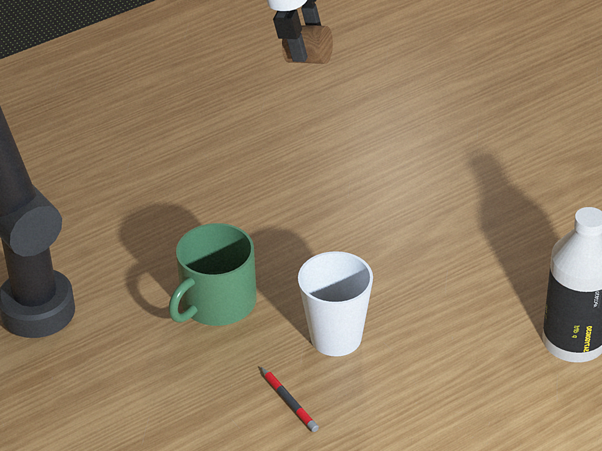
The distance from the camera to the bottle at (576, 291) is 1.67 metres.
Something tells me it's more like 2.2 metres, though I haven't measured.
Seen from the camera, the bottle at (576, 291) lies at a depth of 1.67 metres.
